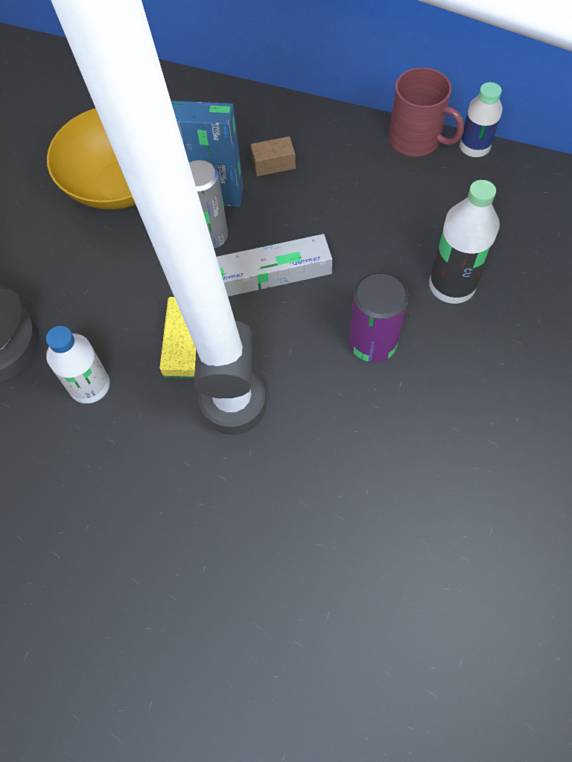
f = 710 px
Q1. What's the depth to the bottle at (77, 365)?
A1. It's 0.862 meters away.

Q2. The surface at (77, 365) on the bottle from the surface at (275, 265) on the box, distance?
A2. 0.305 meters

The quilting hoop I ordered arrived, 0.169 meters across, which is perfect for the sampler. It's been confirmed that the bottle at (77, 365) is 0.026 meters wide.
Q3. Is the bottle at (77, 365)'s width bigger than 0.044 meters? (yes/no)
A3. No

